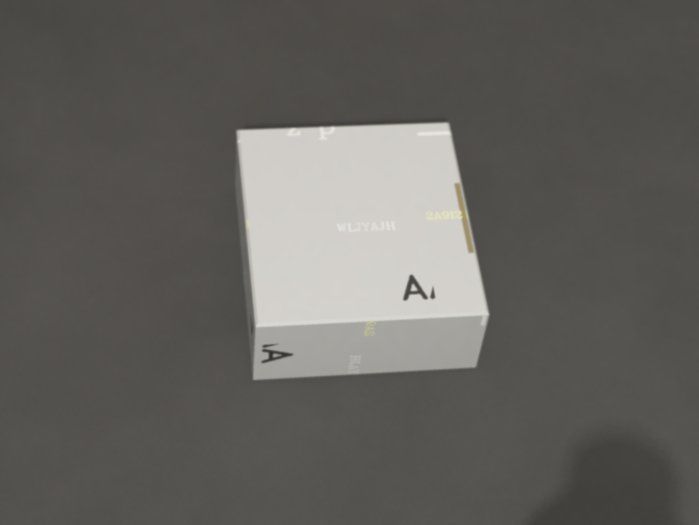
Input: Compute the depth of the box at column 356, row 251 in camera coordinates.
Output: Approximately 463 mm.
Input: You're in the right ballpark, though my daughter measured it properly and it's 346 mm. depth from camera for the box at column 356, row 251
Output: It's 346 mm, as stated.
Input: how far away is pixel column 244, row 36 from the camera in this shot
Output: 417 mm from the camera.
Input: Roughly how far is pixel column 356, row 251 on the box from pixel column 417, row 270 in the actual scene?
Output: It comes to 14 mm.
